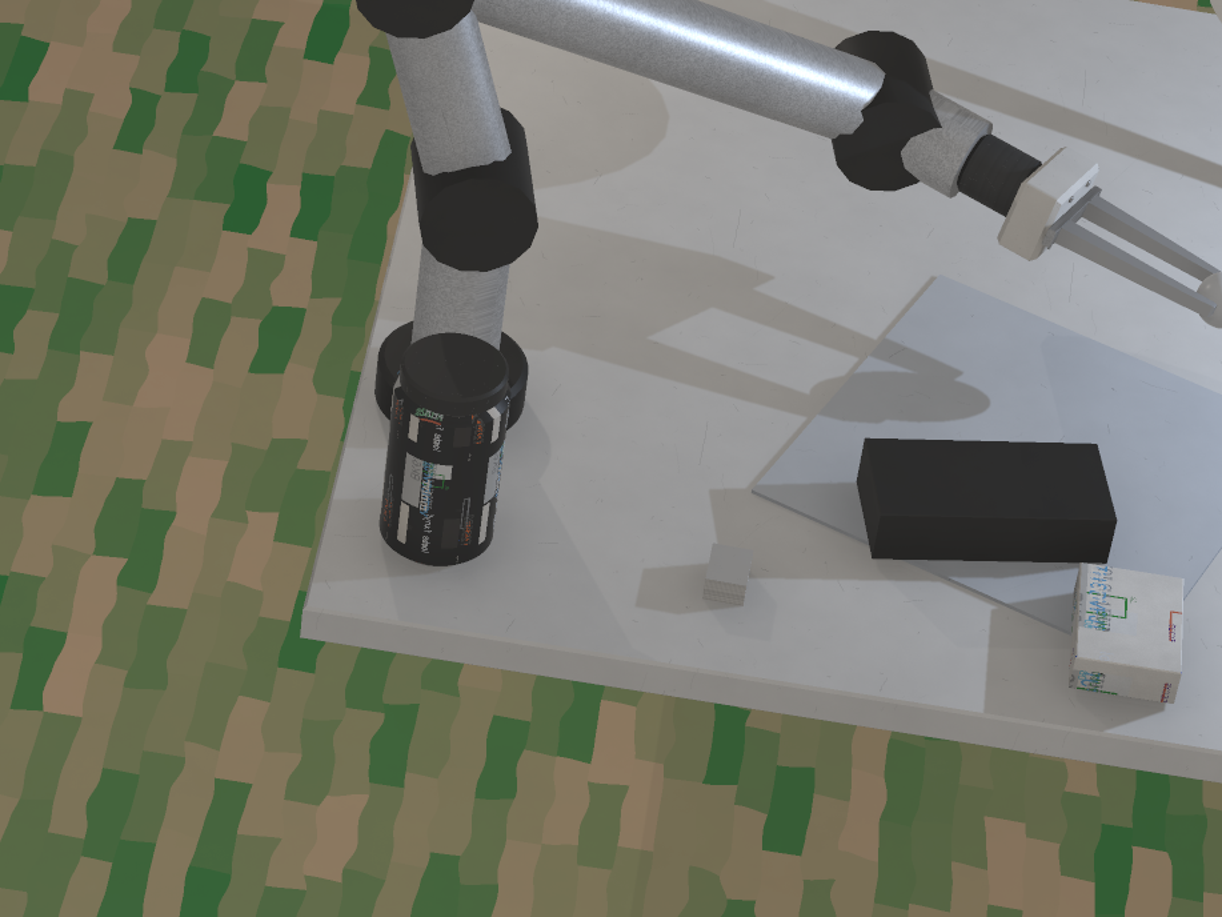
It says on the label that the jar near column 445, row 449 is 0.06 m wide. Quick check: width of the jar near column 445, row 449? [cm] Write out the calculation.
True span = 6.0 cm (your figure)
No estimate is needed, so the answer is 6.0 cm.
